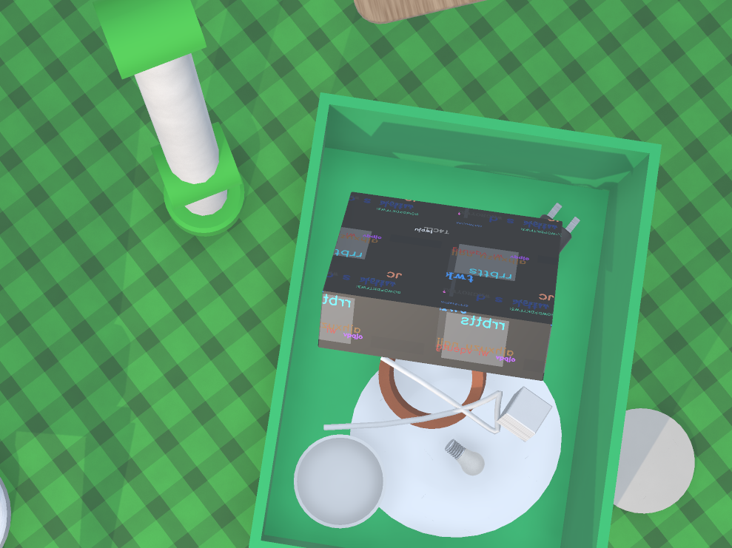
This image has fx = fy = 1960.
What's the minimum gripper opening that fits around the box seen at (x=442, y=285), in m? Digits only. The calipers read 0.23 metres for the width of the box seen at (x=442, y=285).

0.23

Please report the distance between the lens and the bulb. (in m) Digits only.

2.17

